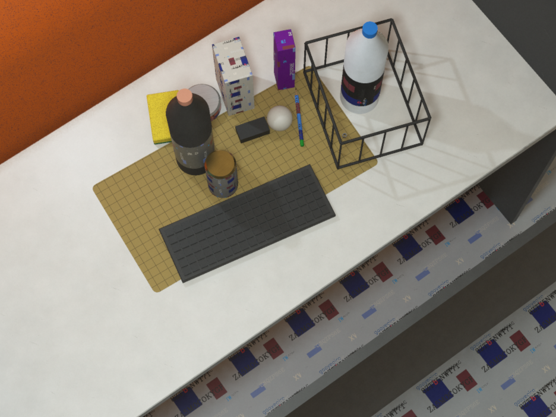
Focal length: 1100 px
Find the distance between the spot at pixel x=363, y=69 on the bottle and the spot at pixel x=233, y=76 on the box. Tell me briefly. Looks like 1 foot.
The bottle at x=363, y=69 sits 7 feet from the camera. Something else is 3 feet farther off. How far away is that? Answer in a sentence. That comes to 10 feet.
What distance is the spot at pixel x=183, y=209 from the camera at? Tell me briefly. 7 feet from the camera.
